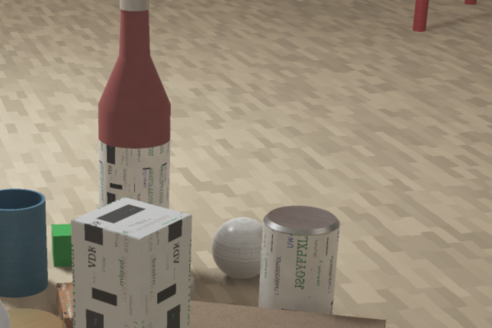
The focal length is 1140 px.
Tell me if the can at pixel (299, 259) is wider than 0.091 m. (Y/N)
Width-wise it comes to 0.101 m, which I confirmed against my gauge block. Y
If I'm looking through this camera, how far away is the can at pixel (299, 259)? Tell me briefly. 1.499 m.
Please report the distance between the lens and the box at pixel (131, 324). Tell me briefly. 1.198 m.
